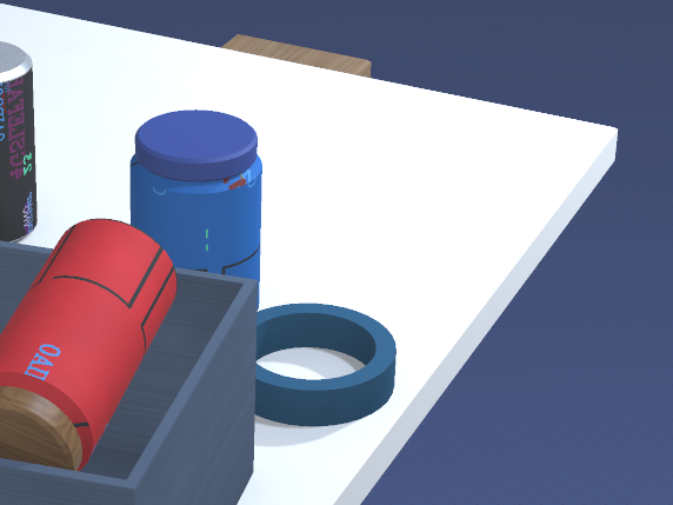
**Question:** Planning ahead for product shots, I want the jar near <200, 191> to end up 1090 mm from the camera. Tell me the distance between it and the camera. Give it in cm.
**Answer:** 126

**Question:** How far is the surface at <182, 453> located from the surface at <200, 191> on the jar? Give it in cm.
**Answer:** 26.3

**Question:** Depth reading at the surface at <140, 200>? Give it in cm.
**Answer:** 127.8

